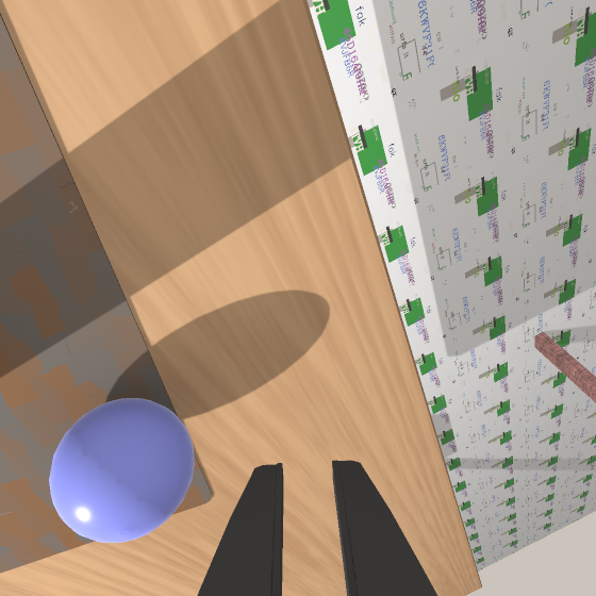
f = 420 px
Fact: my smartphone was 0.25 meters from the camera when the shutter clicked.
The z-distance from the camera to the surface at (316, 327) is 0.243 meters.
